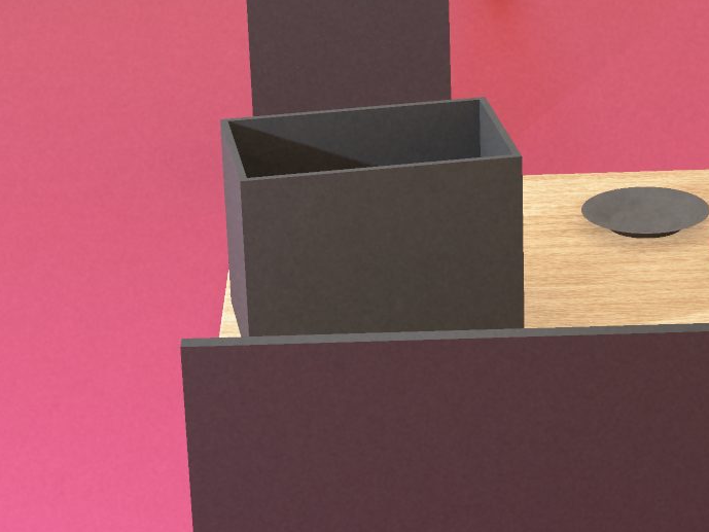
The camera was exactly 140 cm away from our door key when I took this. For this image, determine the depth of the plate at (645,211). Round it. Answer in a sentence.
The camera is separated from the plate at (645,211) by 321 cm.
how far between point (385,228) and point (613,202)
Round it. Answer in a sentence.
Point (385,228) and point (613,202) are 52 cm apart.
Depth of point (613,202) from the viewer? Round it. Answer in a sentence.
Along the camera's viewing axis, point (613,202) is 322 cm out.
